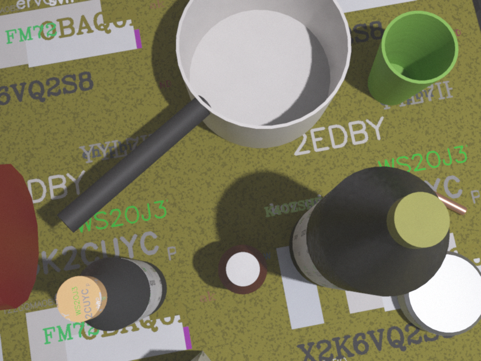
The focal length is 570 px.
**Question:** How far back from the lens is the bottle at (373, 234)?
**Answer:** 33.7 centimeters

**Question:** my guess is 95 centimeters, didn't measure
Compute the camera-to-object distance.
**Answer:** 33.7 centimeters

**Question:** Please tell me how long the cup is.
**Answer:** 10.4 centimeters

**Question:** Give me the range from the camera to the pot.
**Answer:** 63.7 centimeters

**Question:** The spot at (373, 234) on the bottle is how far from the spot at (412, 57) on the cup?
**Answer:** 34.1 centimeters

